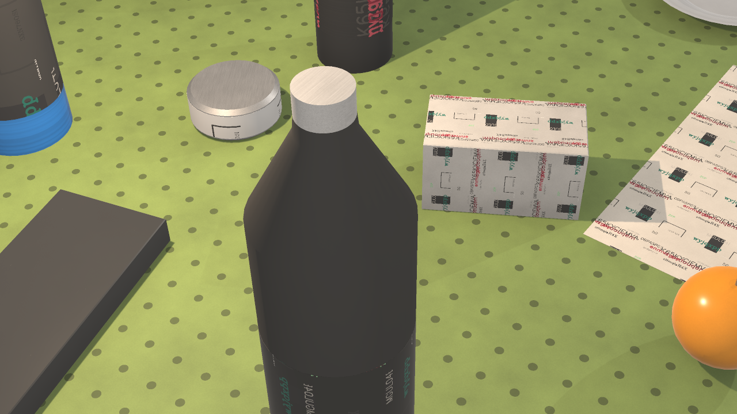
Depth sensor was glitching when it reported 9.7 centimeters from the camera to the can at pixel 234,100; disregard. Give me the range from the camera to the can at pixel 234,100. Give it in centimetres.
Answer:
91.4 centimeters or so.
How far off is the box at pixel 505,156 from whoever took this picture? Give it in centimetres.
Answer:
Around 80.5 centimeters.
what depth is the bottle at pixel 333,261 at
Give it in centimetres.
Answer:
About 48 centimeters from the camera.
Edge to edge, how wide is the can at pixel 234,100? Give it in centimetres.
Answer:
Around 8.2 centimeters, I'd say.
